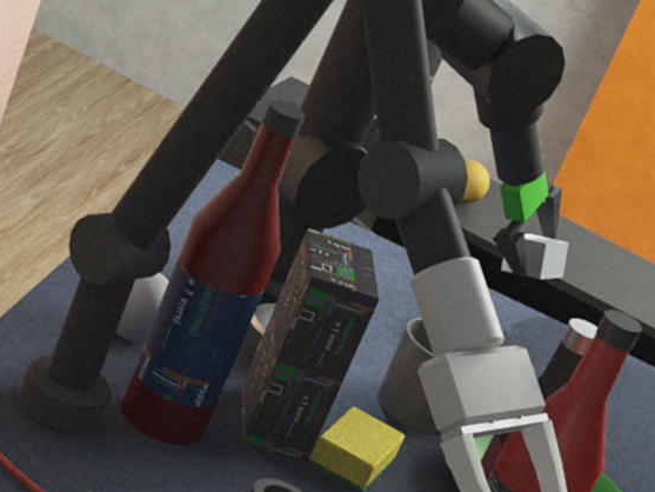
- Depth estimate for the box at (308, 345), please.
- 1.72 meters
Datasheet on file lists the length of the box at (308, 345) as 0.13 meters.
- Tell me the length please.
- 0.13 meters
